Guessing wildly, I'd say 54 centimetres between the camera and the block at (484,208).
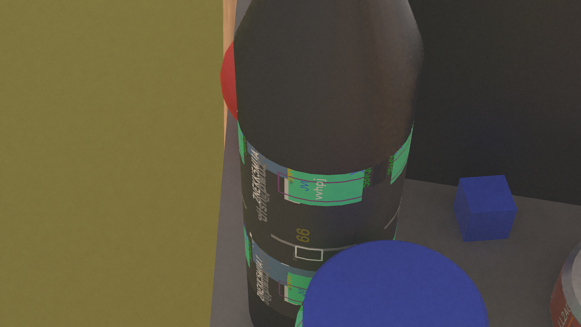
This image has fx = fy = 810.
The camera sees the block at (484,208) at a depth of 47.2 centimetres.
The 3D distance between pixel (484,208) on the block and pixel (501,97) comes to 6.5 centimetres.
